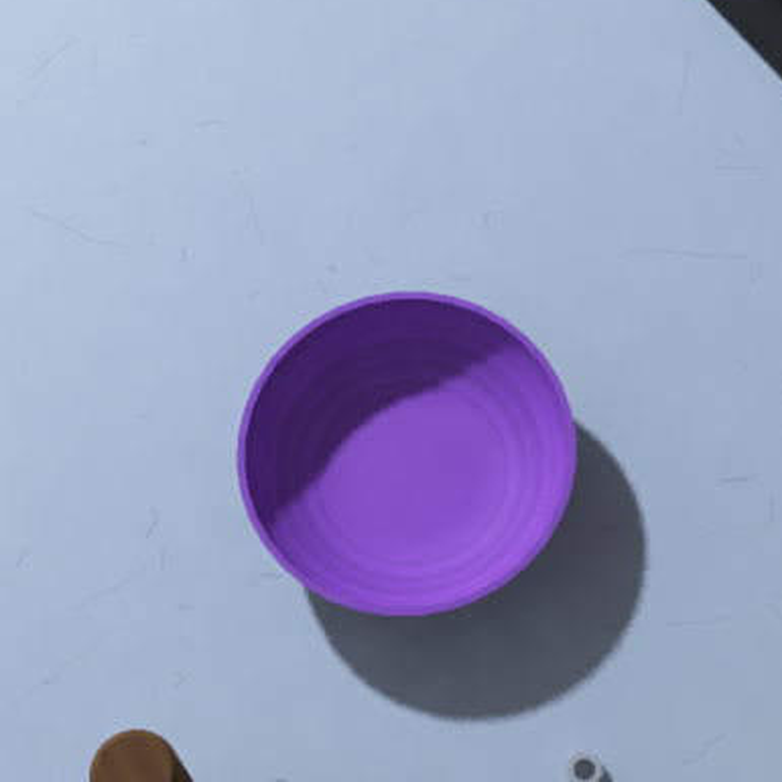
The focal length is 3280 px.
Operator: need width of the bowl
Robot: around 0.13 m
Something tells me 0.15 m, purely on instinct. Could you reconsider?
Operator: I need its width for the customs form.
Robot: around 0.13 m
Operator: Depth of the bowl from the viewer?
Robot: around 1.3 m
